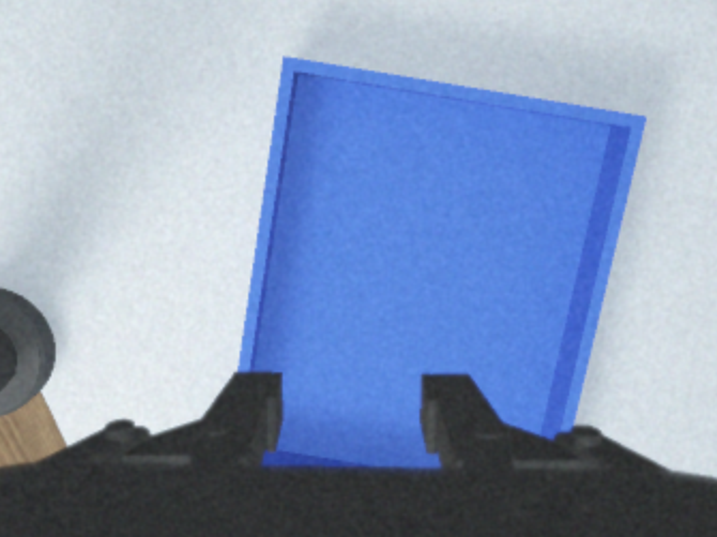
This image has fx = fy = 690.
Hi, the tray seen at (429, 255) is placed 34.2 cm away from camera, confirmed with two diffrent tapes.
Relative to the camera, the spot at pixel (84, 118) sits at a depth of 32.8 cm.
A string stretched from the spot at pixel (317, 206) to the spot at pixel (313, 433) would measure 11.8 cm.
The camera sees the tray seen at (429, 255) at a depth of 34.2 cm.
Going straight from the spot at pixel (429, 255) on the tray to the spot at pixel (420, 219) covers 1.9 cm.
